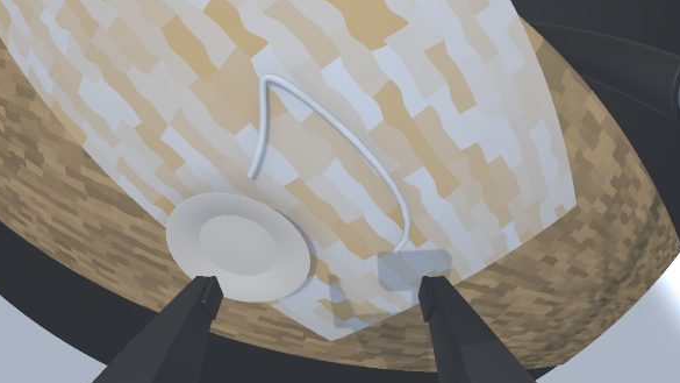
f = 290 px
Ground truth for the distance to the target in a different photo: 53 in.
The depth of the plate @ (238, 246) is 11 in.
